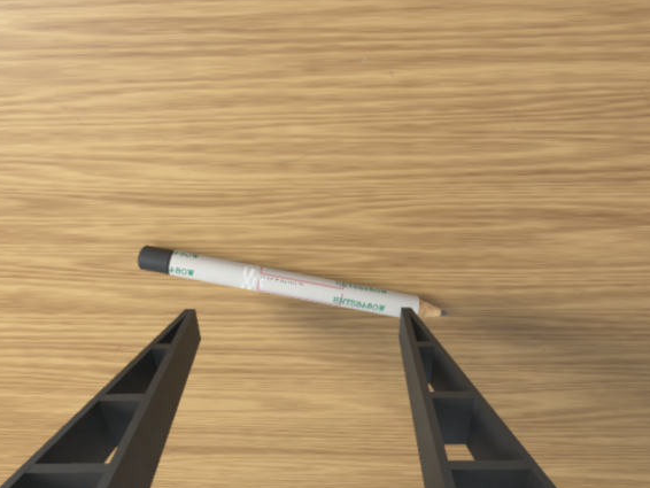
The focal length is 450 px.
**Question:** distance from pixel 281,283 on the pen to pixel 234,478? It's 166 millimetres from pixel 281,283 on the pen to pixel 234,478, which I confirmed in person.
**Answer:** 166 millimetres.

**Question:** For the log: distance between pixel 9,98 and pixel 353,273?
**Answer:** 154 millimetres.

